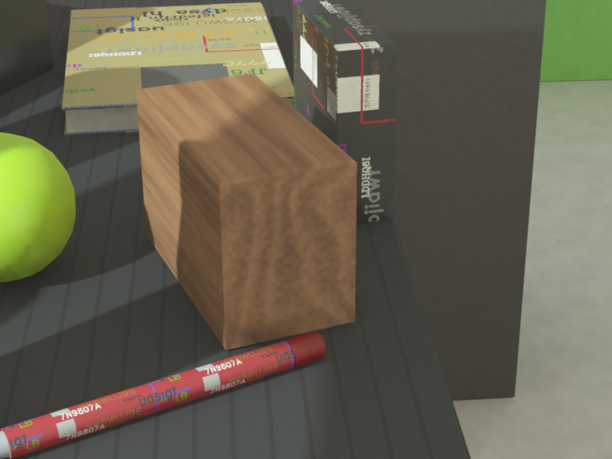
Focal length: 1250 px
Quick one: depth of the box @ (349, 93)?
0.542 m.
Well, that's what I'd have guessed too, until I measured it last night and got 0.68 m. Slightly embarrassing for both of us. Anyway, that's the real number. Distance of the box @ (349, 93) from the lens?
0.68 m.
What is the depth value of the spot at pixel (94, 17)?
1.016 m.
